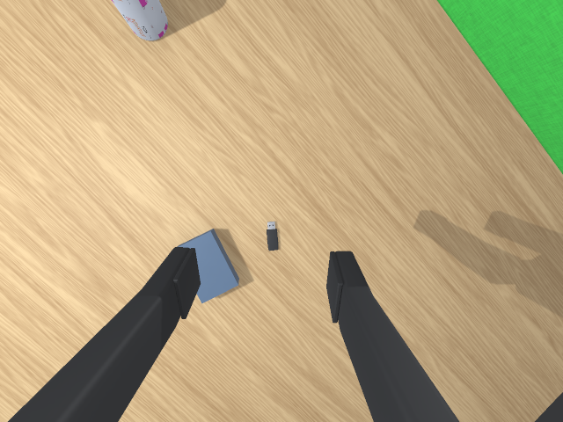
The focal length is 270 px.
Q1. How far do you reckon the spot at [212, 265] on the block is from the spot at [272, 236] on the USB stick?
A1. About 4 inches.

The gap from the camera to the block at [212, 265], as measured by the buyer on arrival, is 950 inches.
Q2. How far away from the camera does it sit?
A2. That 950 inches doesn't fit this picture. I'd estimate 15.6 inches.

